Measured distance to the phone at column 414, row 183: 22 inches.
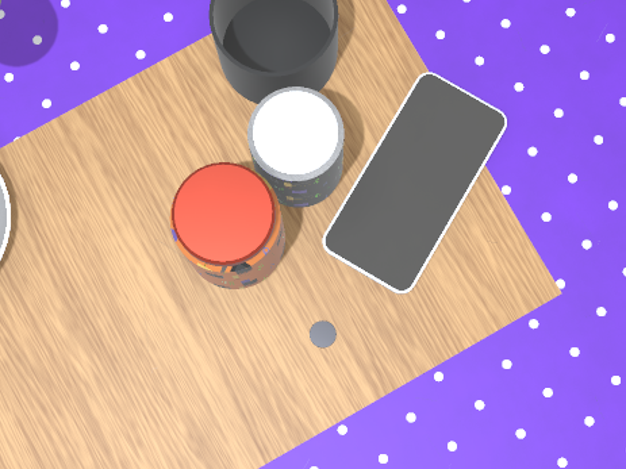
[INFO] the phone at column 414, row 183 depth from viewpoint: 22 inches
